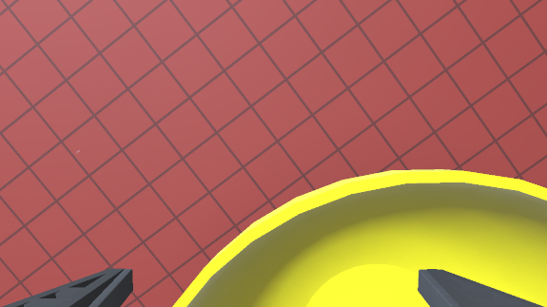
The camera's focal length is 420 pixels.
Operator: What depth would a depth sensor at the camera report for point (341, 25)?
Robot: About 17.7 centimetres
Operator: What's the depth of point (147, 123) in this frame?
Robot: About 18.4 centimetres
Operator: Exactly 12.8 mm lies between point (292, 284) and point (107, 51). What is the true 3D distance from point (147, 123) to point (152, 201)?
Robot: About 3.5 centimetres
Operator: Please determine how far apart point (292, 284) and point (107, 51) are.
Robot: That 12.8 mm doesn't fit this picture. I'd estimate 12.8 centimetres.
